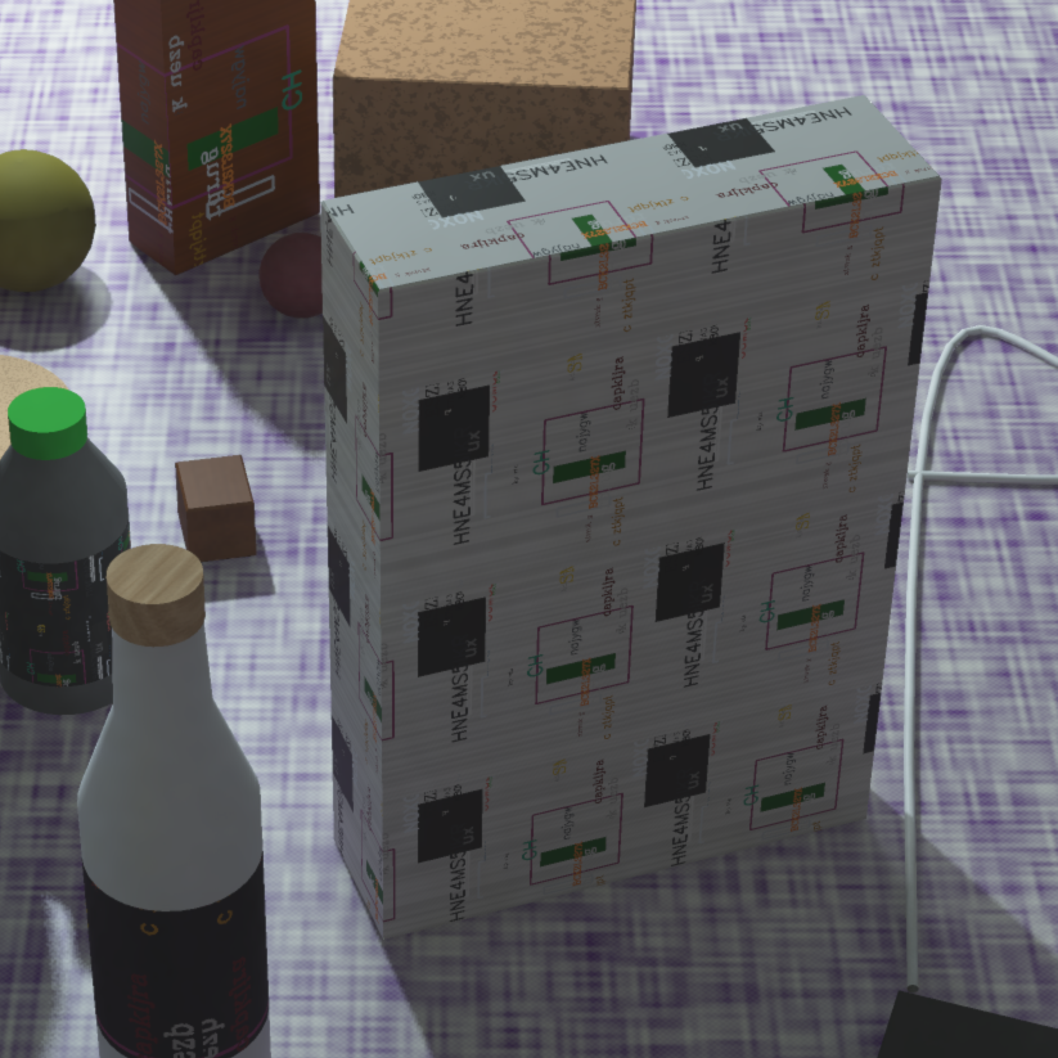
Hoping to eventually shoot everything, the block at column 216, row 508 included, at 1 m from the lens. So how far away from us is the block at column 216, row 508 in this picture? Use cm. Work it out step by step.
True size: about 3.2 cm
Edges: (178, 513), (253, 504)
Size in the image = sqrt((253 - 178)^2 + (513 - 504)^2) = 76 px
Focal length: about 3260 px
Depth = focal length * true size / size in the image = 3260 * 3.2 / 76 = 137.3 cm
